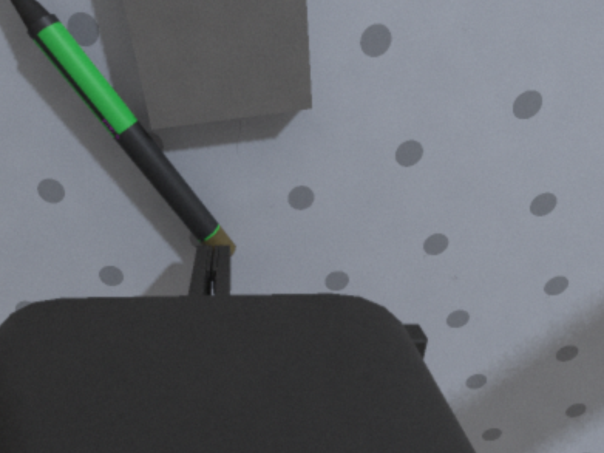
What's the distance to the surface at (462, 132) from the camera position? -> 14 centimetres.
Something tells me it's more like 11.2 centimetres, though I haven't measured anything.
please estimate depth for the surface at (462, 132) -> 14 centimetres.
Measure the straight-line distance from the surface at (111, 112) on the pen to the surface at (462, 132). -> 11.8 centimetres.
